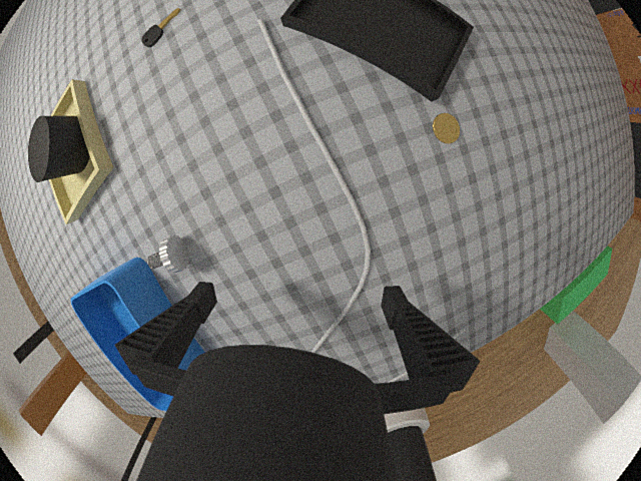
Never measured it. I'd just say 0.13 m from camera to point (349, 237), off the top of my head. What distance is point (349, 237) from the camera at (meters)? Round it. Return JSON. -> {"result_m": 0.17}
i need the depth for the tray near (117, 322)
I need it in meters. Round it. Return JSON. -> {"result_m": 0.2}
